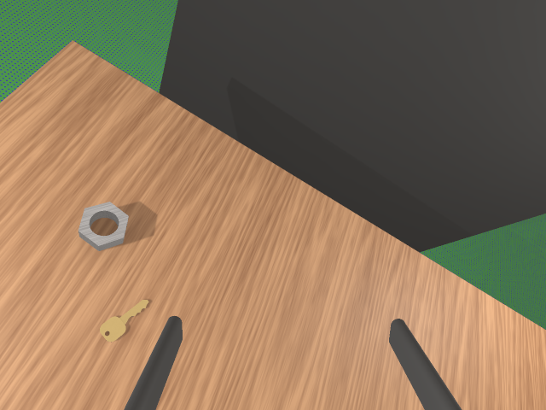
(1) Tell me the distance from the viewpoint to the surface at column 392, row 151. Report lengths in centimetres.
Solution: 80.4 cm
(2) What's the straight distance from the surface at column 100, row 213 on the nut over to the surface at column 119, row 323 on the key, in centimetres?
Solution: 10.4 cm
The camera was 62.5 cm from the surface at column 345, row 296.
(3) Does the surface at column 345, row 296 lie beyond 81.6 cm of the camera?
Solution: no
